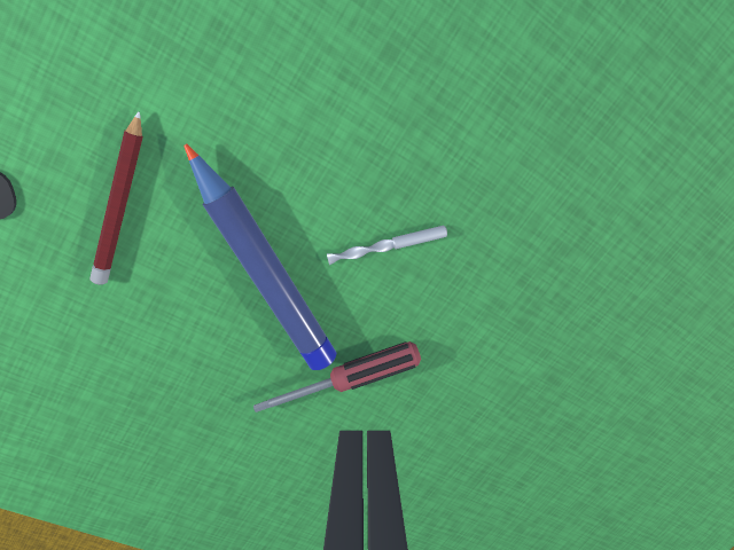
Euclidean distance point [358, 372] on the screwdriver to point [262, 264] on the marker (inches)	3.6
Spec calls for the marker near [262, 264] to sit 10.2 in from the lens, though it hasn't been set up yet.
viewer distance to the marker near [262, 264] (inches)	11
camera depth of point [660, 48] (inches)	11.1
